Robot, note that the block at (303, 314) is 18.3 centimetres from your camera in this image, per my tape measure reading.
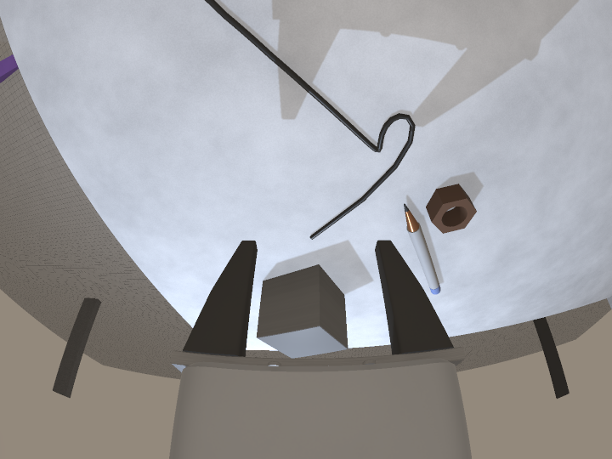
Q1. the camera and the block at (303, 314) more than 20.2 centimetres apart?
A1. no

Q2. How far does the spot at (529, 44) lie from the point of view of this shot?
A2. roughly 8.8 centimetres

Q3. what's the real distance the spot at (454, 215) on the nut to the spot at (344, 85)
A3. roughly 10 centimetres

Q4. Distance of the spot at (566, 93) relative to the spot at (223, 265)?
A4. roughly 24.5 centimetres

